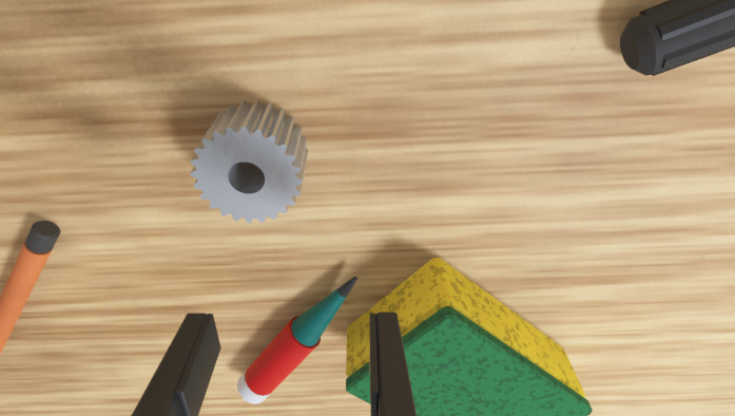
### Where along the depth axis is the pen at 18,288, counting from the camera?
184 millimetres

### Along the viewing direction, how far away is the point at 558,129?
161 millimetres

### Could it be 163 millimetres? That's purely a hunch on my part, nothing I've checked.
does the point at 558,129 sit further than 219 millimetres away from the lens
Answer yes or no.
No

